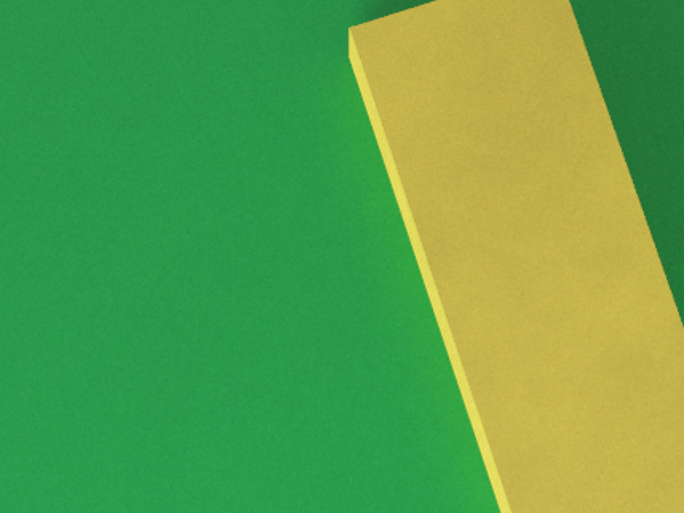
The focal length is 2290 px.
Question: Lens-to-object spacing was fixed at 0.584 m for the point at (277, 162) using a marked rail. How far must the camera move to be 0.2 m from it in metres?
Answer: 0.384

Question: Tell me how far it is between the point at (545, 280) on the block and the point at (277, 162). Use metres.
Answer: 0.08

